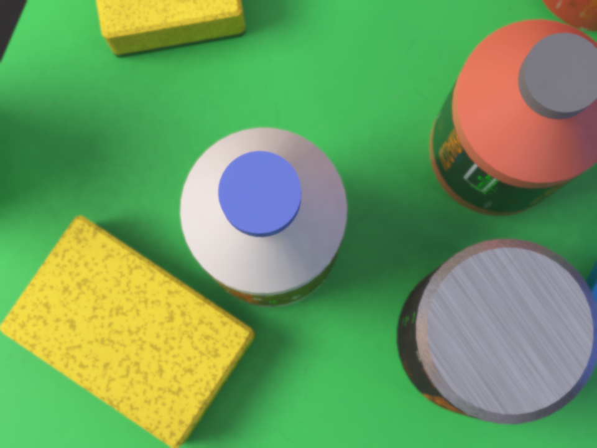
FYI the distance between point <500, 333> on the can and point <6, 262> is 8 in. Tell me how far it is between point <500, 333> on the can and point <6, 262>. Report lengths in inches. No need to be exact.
8
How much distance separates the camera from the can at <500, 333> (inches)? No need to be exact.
15
